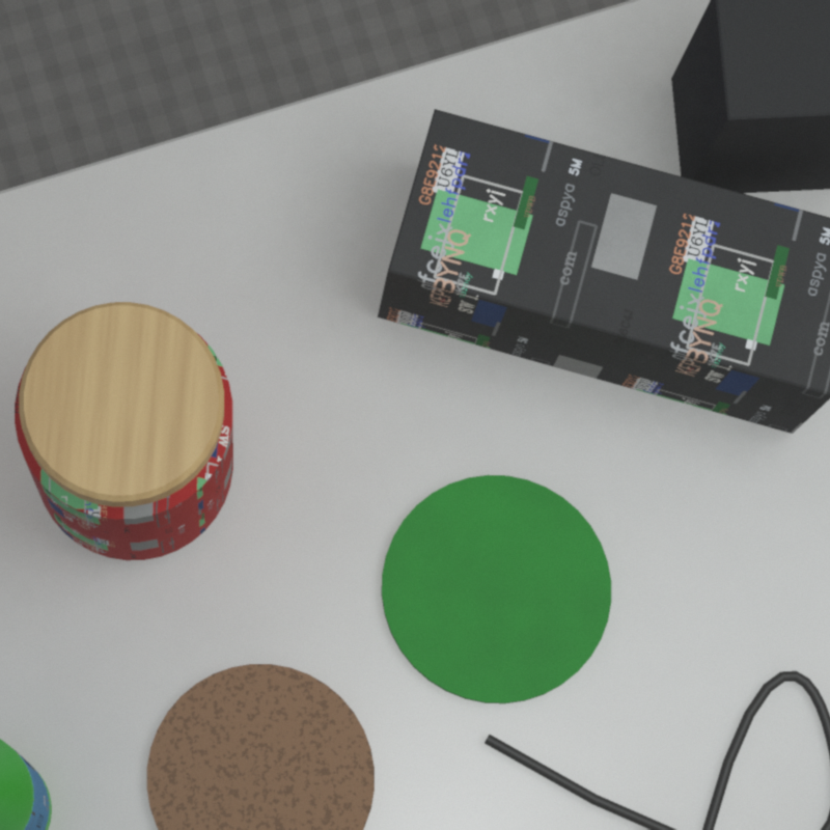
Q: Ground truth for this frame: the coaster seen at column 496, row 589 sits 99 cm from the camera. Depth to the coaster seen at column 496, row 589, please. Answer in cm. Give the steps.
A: Depth ≈ 99.0 cm (as stated)
There's nothing to calculate: the depth is 99.0 cm.
